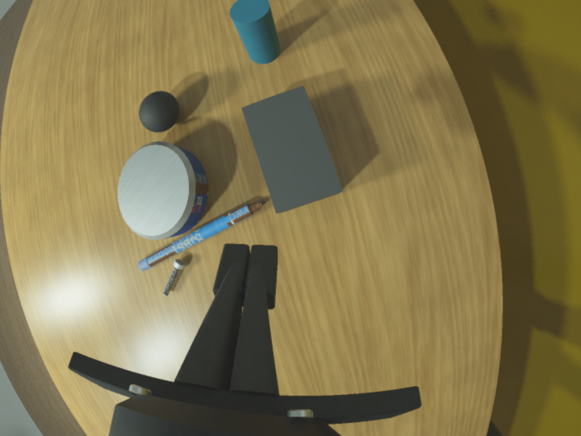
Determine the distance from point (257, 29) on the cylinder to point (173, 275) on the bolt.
0.225 m
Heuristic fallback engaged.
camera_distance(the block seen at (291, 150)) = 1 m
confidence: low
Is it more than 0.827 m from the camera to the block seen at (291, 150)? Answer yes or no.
no
